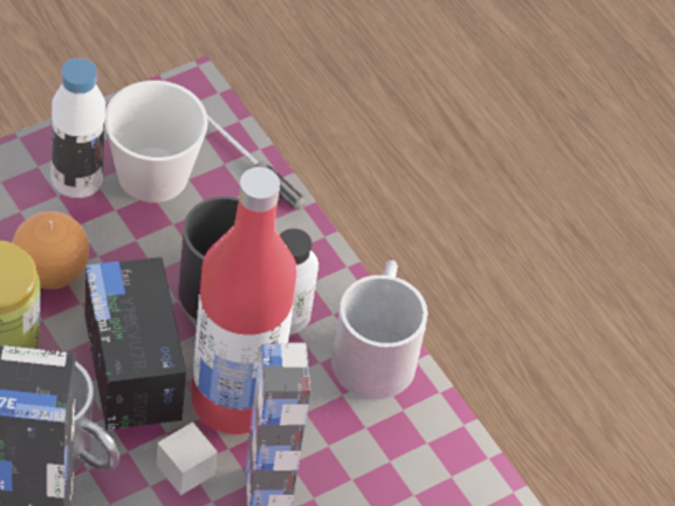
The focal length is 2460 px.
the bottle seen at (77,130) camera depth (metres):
2.2
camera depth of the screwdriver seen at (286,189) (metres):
2.2
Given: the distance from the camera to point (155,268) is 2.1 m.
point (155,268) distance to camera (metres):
2.1
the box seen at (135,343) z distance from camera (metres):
2.1
